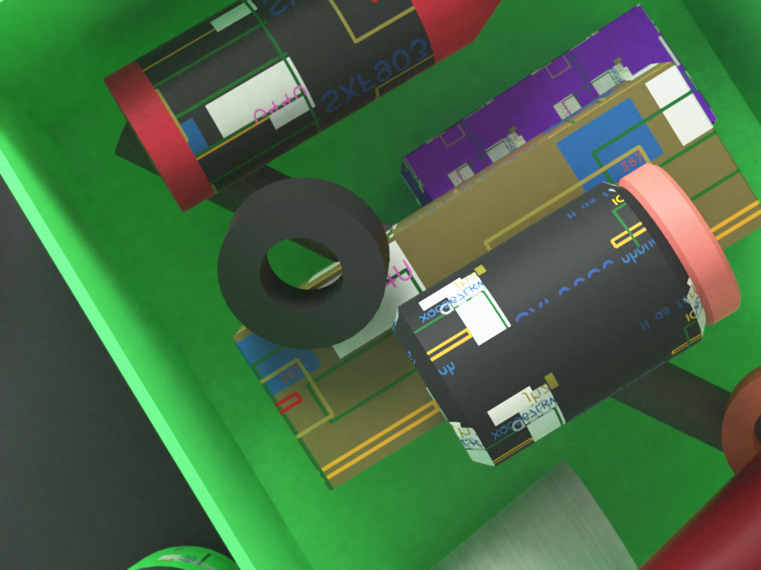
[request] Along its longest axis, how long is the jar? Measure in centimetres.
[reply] 11.6
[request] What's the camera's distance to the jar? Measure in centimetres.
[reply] 63.7
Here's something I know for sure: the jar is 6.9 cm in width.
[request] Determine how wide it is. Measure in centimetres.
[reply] 6.9
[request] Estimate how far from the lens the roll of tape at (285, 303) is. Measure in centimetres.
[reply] 69.7
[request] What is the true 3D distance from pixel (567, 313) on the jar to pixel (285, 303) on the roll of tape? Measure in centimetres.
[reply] 11.9
